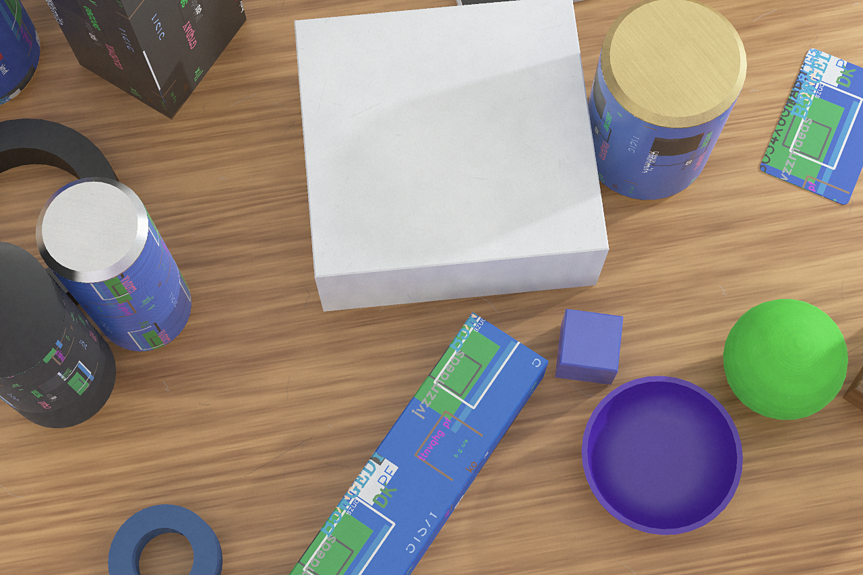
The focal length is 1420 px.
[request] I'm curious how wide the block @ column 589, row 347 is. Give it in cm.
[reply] Around 3.2 centimeters across.
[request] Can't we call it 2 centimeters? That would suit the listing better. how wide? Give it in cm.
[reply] 3.2 centimeters
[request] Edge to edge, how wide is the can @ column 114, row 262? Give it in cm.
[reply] Roughly 5.3 centimeters.
